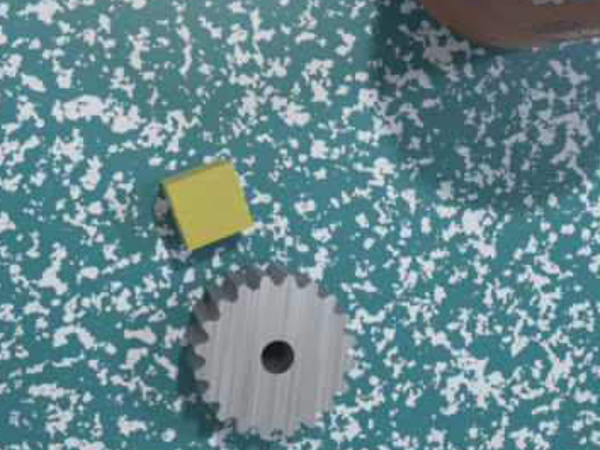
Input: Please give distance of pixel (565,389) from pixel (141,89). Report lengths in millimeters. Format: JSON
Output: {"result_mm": 160}
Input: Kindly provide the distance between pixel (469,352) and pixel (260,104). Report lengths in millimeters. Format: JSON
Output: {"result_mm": 99}
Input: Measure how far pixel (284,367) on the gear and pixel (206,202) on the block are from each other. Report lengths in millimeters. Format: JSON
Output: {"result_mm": 49}
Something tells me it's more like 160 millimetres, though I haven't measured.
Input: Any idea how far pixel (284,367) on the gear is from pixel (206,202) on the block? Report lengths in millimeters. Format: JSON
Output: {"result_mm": 49}
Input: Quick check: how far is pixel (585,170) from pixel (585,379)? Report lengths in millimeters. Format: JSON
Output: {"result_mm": 66}
